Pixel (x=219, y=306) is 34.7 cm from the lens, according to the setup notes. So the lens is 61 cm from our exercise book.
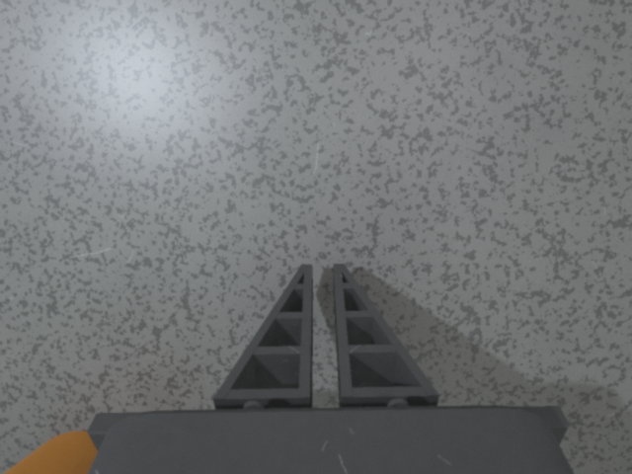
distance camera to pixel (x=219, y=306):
34.7 cm
